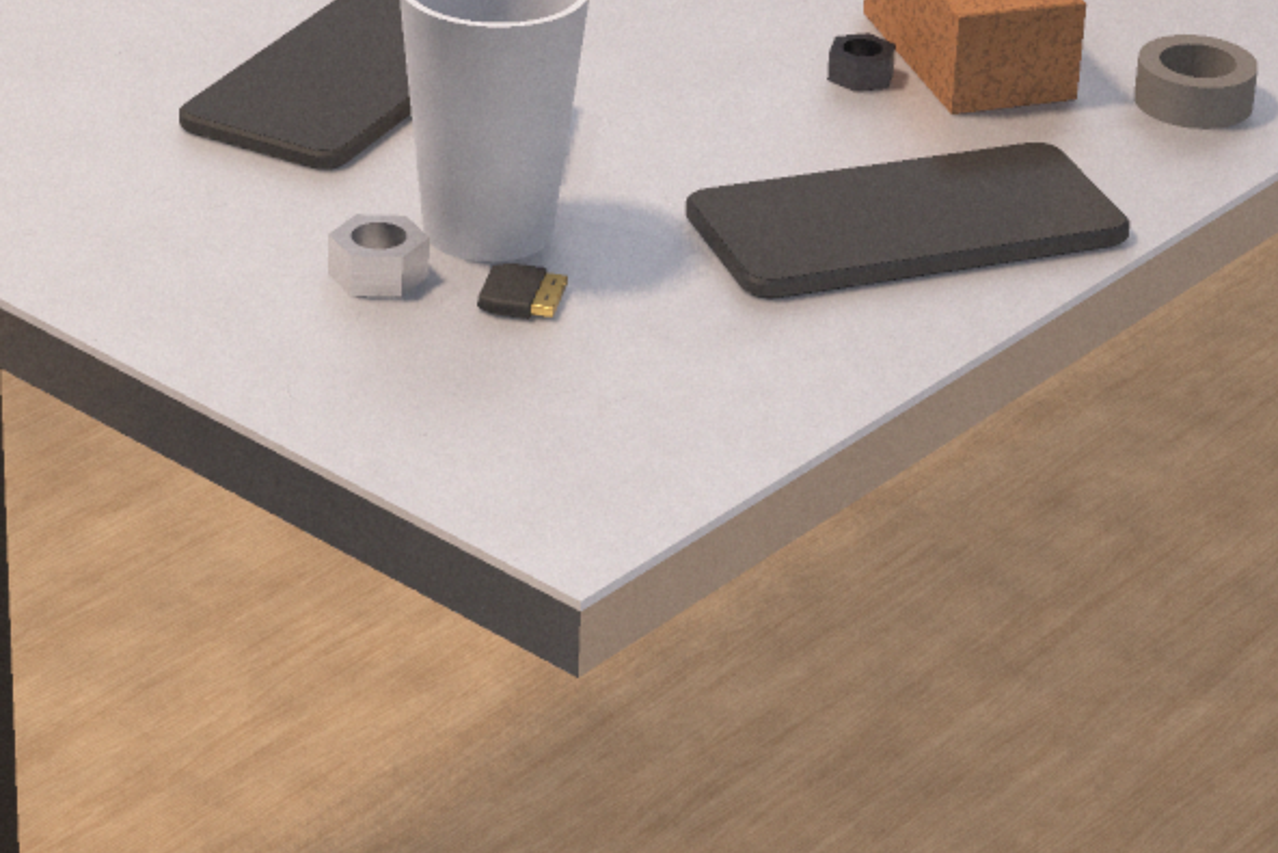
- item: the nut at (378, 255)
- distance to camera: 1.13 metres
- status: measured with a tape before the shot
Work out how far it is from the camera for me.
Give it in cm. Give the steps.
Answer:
Depth = 113.0 cm (given)
There's nothing to calculate: the depth is 113.0 cm.
